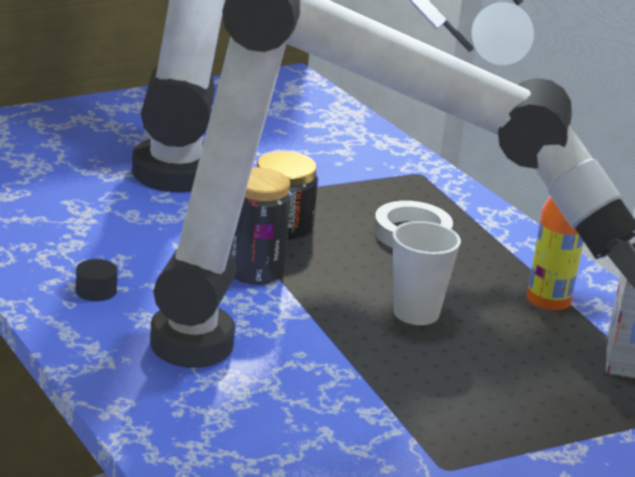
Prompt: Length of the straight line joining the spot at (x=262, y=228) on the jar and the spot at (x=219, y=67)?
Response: Just about 0.72 m.

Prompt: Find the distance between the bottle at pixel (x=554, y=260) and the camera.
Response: I'd estimate 1.85 m.

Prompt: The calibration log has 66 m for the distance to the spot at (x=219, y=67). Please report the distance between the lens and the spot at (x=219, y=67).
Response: 66 m can't be right. It looks like about 2.48 m.

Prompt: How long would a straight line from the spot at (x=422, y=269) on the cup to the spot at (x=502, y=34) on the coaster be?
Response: My estimate is 0.43 m.

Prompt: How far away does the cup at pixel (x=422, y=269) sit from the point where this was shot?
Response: About 1.78 m.

